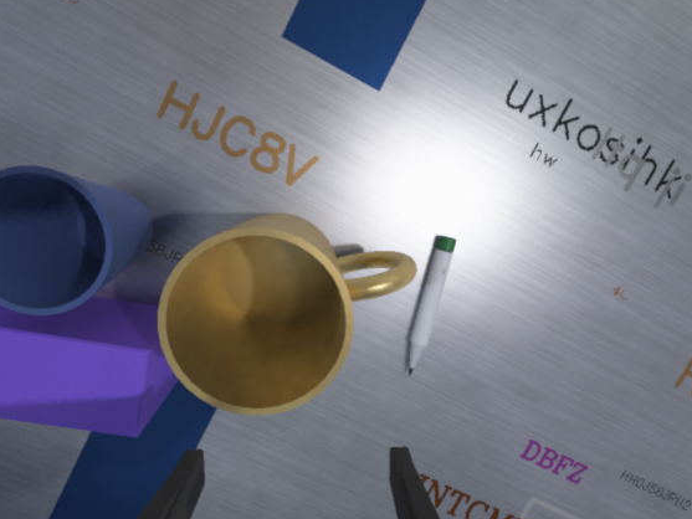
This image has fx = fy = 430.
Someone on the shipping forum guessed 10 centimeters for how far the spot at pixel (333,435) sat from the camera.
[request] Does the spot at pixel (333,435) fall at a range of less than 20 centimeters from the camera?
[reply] No.
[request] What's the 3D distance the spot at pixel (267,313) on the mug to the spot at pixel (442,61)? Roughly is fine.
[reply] 19 centimeters.
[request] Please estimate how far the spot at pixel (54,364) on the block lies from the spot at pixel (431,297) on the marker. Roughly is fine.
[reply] 21 centimeters.
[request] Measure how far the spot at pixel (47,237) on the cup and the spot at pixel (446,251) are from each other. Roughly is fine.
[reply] 23 centimeters.
